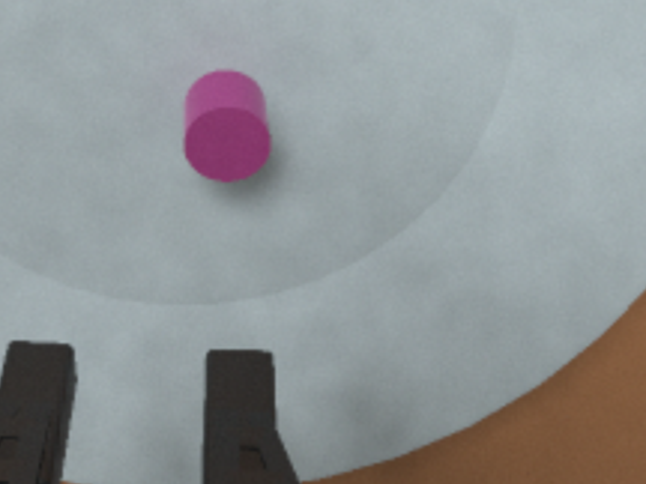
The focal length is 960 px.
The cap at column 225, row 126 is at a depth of 20.5 cm.
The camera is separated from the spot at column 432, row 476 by 32.1 cm.
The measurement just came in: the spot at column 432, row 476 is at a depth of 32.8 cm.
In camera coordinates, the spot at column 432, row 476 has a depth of 32.8 cm.
